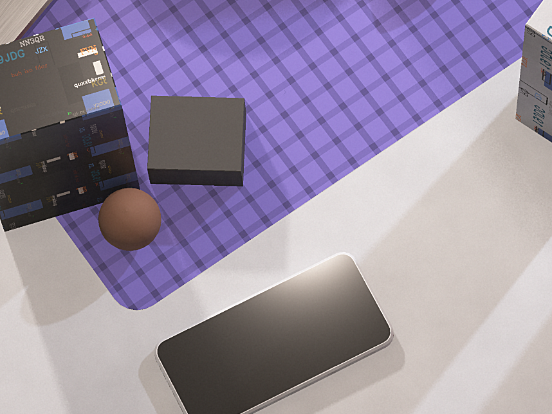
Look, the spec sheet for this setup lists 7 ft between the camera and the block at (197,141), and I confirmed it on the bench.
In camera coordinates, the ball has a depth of 6.9 ft.
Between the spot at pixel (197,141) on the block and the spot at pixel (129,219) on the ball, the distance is 0.2 ft.
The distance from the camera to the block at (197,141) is 7 ft.
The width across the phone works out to 0.2 ft.
